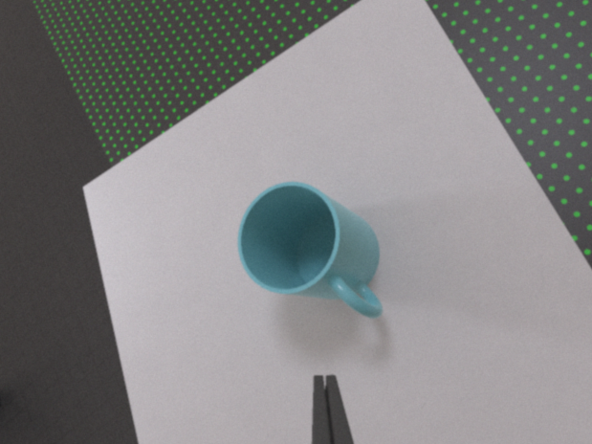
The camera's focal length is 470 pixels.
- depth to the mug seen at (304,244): 17.8 inches
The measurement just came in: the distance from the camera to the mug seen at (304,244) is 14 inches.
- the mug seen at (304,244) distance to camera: 14 inches
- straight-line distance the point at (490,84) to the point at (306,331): 8.5 inches
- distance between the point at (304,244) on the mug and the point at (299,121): 4 inches
